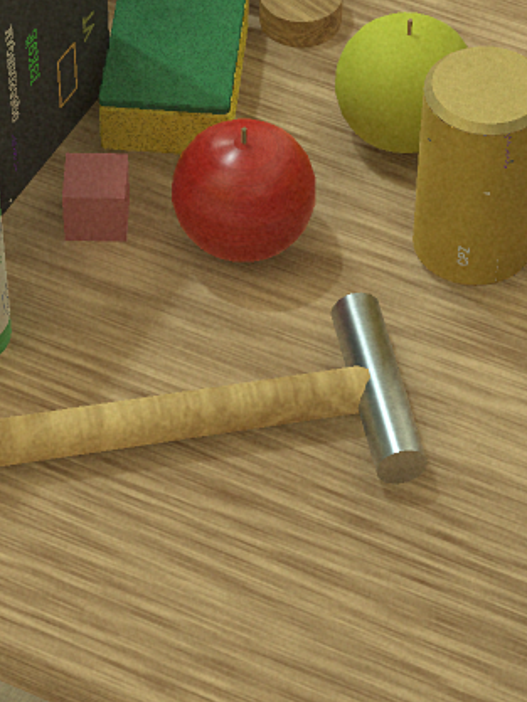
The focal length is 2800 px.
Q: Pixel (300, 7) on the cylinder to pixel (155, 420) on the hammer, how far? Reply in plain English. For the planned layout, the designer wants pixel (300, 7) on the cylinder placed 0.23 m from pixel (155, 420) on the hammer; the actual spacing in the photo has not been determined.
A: Estimated: 0.33 m.
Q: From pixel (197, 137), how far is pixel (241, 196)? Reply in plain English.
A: That's roughly 0.05 m.
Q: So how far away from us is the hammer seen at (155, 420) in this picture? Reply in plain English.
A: 1.44 m.
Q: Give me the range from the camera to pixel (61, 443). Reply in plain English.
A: It's about 1.43 m away.
